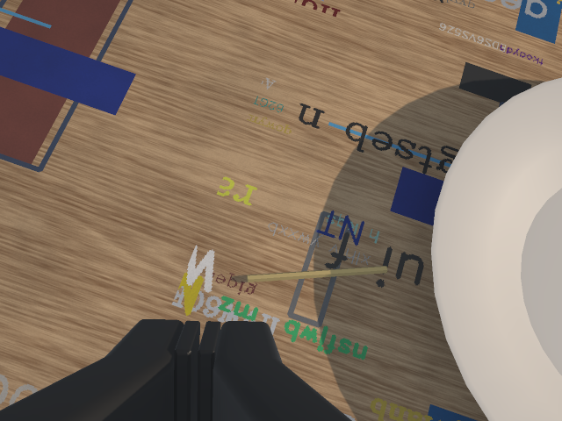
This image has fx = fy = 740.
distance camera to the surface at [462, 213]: 37.2 centimeters
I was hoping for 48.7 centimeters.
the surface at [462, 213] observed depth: 37.2 centimeters
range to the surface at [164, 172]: 38 centimeters
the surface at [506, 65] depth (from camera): 43.7 centimeters
